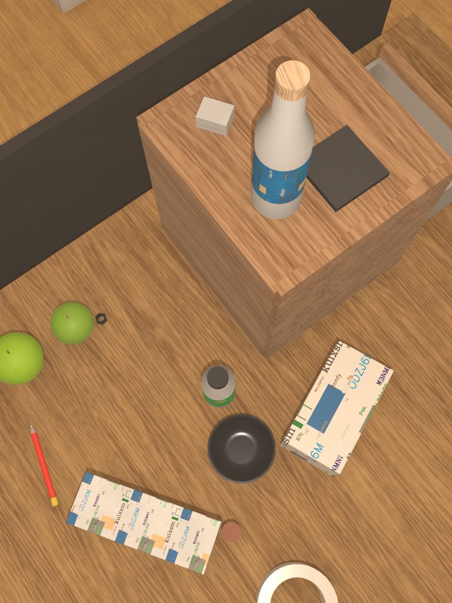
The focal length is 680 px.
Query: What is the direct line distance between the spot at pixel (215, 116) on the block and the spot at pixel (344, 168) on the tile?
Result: 16.6 centimetres
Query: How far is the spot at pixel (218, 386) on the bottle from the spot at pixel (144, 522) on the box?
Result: 21.1 centimetres
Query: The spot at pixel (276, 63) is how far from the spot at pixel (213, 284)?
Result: 34.8 centimetres
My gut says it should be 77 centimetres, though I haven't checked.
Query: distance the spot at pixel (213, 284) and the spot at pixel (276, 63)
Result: 34.8 centimetres
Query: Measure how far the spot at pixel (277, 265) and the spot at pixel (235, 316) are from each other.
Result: 29 centimetres
